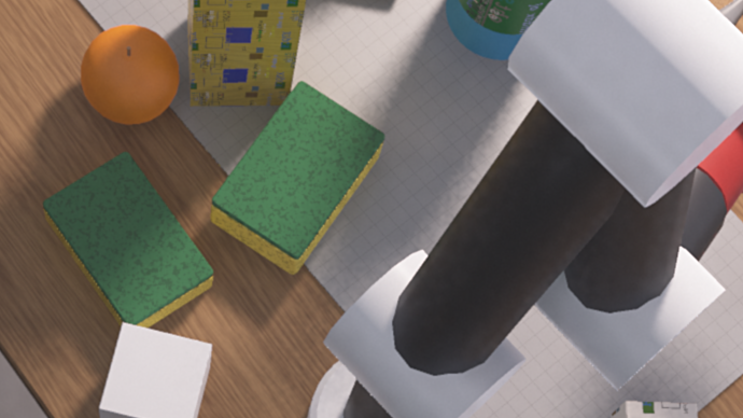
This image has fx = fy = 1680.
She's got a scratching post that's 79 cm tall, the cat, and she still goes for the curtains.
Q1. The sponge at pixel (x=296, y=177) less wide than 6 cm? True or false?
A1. false

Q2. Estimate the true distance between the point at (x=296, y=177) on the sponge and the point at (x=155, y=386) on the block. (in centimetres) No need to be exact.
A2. around 17 cm

